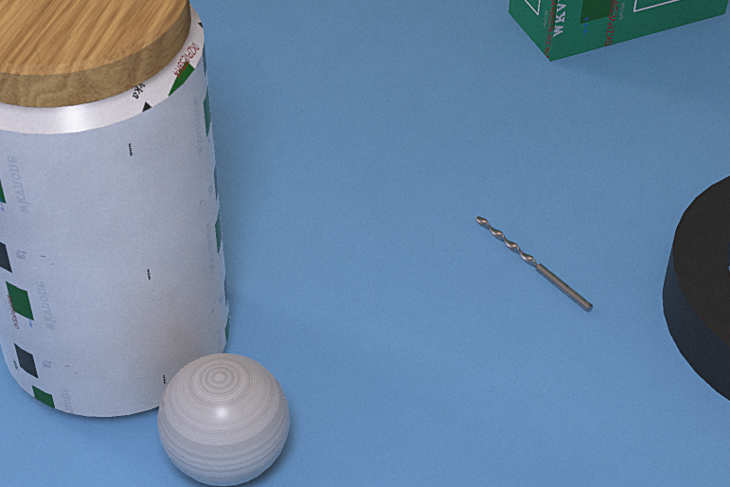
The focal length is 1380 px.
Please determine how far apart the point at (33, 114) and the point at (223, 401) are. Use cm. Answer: 11 centimetres
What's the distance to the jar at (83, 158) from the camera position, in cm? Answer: 38.8 centimetres
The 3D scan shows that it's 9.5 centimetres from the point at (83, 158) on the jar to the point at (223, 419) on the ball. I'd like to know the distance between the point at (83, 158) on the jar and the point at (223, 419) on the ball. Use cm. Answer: 9.5 centimetres
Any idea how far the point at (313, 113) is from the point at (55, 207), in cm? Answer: 20.9 centimetres
